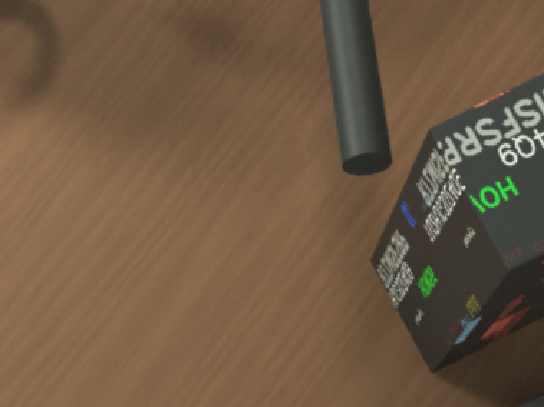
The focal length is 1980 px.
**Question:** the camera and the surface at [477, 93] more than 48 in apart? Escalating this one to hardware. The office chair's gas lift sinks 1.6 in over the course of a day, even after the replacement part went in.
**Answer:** No.

